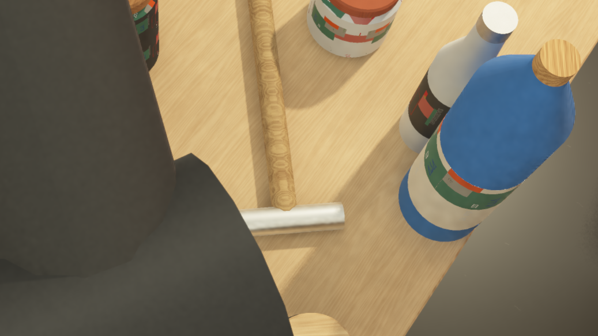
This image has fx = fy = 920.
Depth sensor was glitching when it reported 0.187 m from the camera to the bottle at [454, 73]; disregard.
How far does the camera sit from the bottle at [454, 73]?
The bottle at [454, 73] sits about 0.808 m away.
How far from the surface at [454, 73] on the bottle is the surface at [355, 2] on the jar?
Around 0.141 m, point to point.
